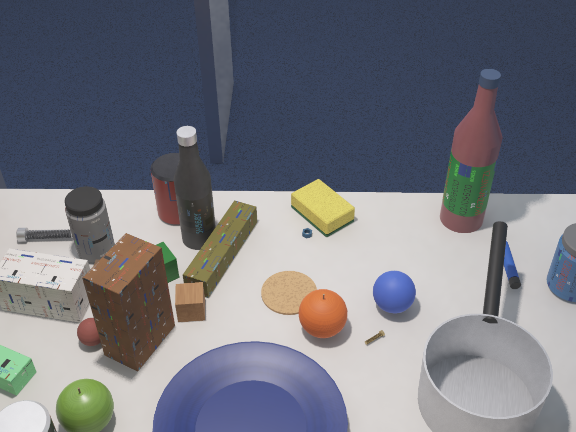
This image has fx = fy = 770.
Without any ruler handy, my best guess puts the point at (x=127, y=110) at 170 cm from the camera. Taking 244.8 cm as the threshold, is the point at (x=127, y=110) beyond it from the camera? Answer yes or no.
yes
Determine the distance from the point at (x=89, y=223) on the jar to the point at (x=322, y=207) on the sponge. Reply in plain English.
I get 39.6 cm.
